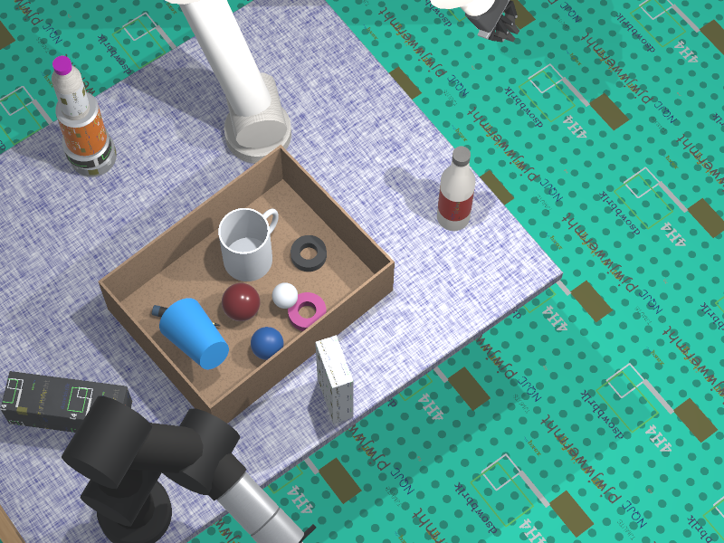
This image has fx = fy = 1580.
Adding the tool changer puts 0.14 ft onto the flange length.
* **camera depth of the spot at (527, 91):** 12.4 ft
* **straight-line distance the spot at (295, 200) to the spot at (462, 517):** 2.9 ft
